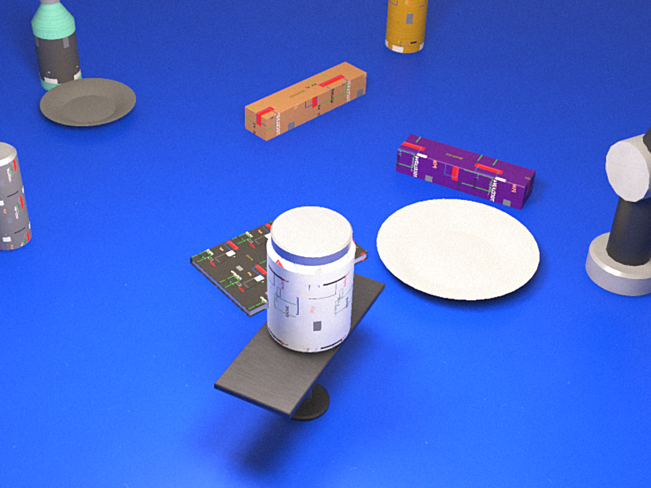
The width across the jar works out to 82 mm.
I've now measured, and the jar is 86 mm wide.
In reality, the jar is 86 mm wide.
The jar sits 1009 mm from the camera.
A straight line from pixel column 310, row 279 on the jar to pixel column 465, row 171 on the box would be 544 mm long.
